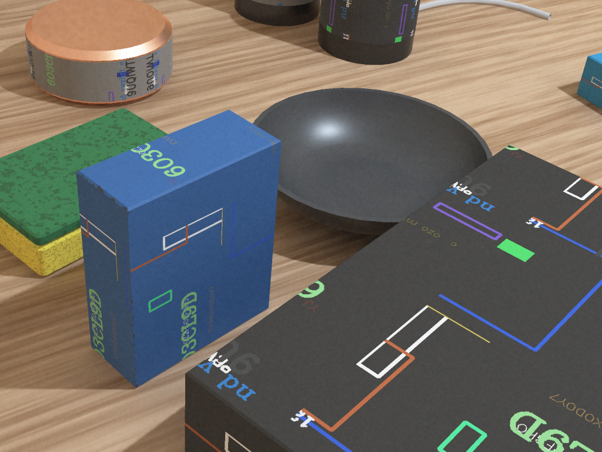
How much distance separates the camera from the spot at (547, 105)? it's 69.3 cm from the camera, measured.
69.3 cm

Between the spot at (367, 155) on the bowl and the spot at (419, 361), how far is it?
approx. 26.1 cm

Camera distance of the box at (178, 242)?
approx. 40 cm

